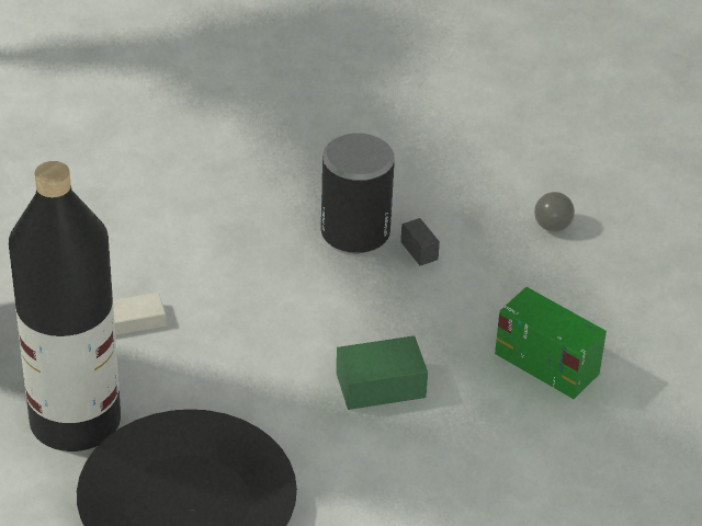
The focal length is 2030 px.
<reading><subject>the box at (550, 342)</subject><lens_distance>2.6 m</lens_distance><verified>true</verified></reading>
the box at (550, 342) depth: 2.6 m
